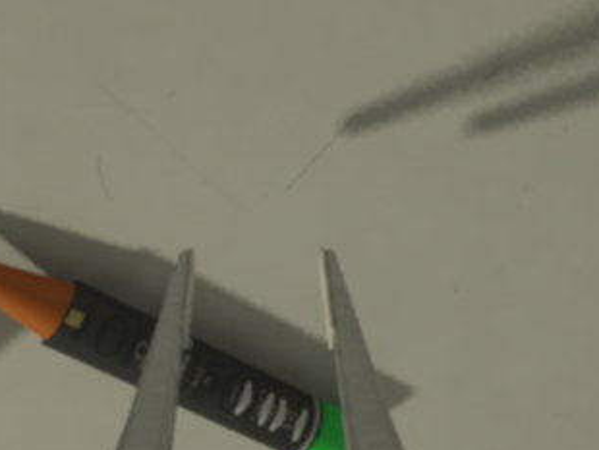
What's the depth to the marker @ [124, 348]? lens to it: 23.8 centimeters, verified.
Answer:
23.8 centimeters
